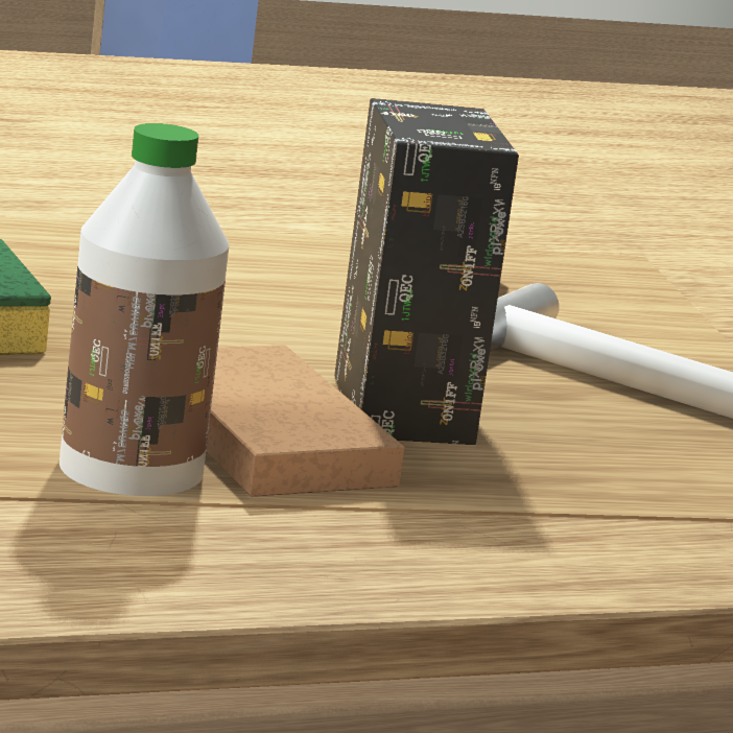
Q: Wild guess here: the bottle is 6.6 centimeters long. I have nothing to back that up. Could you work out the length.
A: My estimate is 17.5 centimeters.
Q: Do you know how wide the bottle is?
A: 6.8 centimeters, roughly.
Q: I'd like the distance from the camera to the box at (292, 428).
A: The camera is 123.1 centimeters from the box at (292, 428).
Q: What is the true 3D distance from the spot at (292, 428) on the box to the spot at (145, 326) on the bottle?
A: It comes to 11 centimeters.
